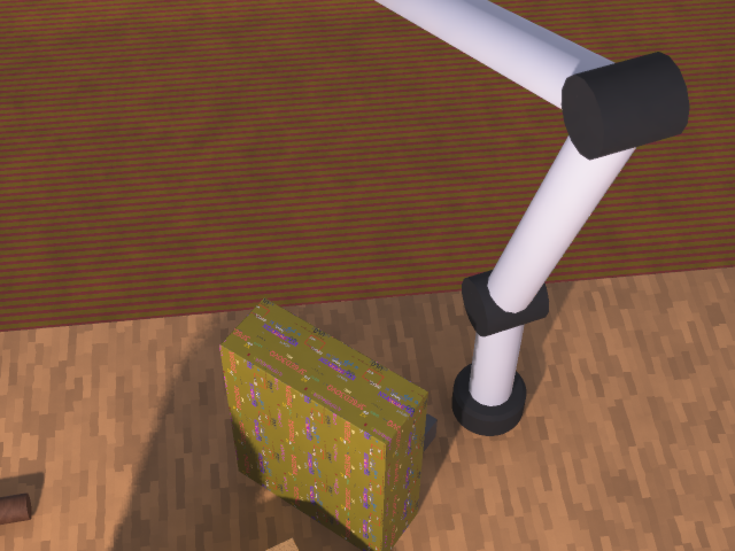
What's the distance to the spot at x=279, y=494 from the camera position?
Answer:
44.4 in
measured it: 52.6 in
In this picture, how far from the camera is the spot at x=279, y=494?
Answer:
52.6 in
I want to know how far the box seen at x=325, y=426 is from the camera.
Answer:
45.2 in
